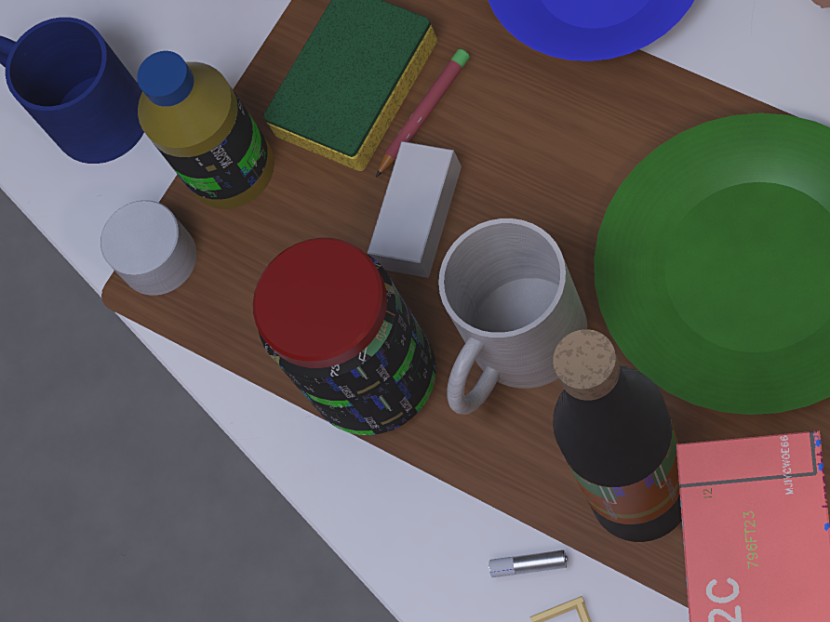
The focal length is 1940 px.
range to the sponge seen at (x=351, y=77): 1227 mm
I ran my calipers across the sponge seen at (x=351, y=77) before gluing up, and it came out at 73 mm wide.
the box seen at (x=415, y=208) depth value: 1194 mm
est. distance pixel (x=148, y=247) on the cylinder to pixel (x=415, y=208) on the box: 167 mm
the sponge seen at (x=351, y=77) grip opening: 73 mm
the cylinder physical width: 61 mm
